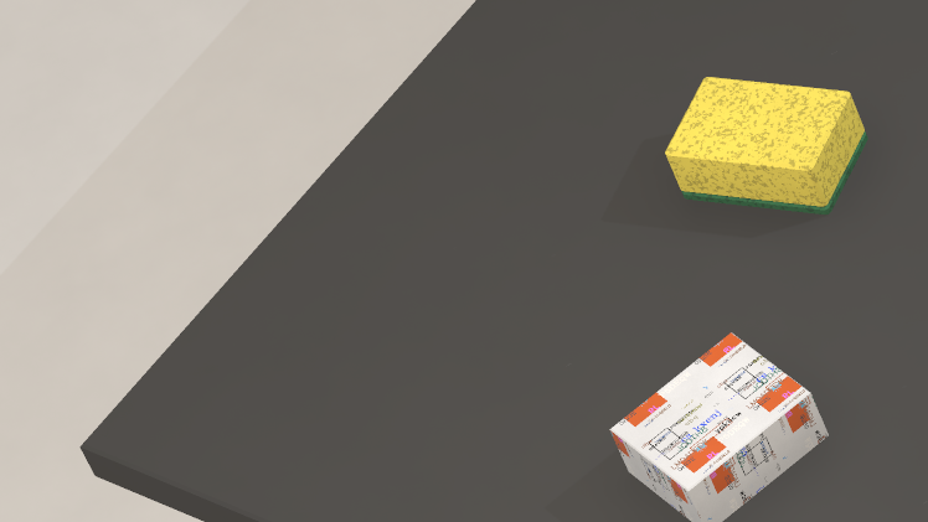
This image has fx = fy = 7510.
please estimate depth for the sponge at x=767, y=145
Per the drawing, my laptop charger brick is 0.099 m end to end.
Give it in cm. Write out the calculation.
True size ≈ 10.7 cm
Endpoints: (673, 135), (858, 155)
Size in the image = sqrt((858 - 673)^2 + (155 - 135)^2) = 186 px
Depth = focal length * true size / size in the image = 7510 * 10.7 / 186 = 432.0 cm
